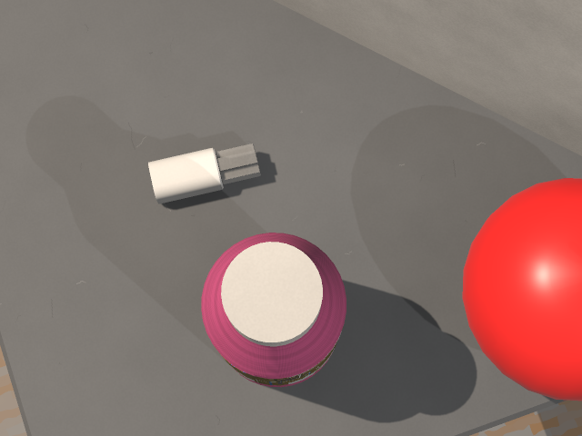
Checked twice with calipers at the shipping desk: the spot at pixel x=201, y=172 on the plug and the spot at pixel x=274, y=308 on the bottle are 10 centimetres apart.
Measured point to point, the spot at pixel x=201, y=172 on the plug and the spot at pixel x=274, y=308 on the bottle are 10 centimetres apart.
